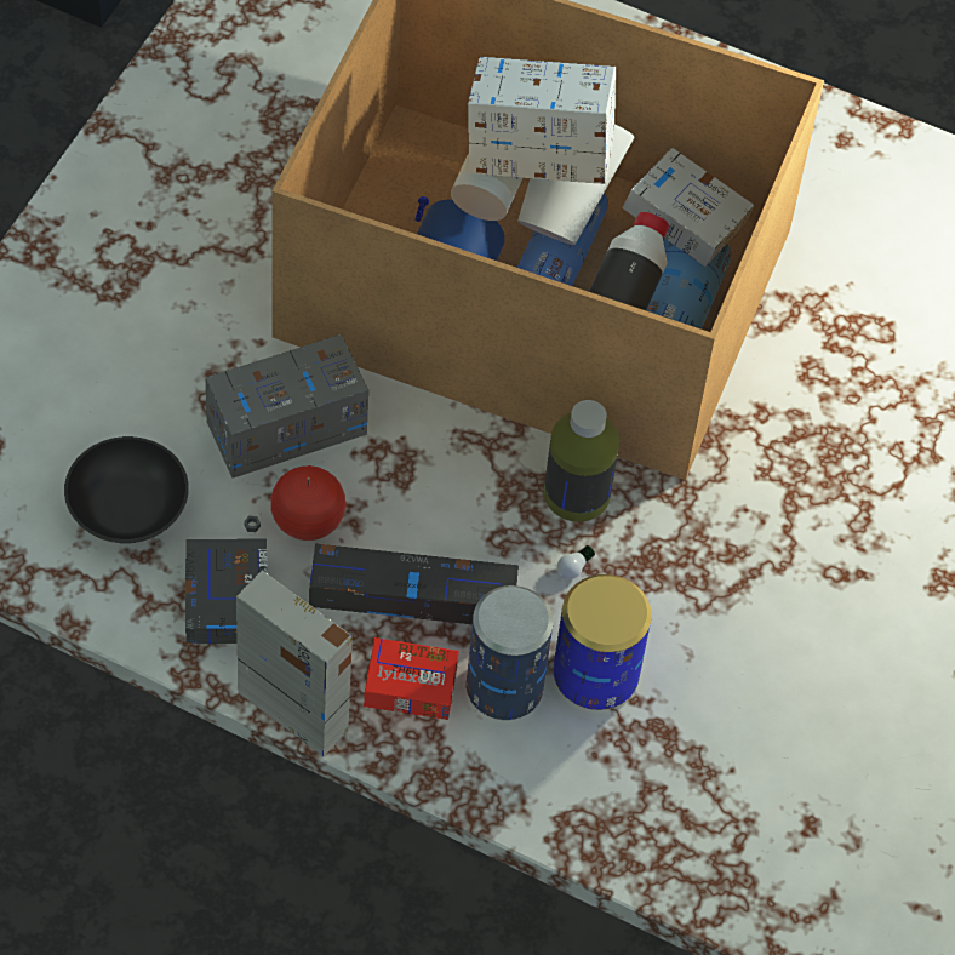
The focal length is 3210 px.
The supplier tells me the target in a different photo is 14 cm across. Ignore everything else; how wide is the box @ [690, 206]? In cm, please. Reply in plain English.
Looks like 10 cm.
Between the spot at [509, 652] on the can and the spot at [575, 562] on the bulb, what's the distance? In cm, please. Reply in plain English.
It comes to 19 cm.
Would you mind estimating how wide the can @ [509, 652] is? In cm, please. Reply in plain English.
Roughly 6 cm.
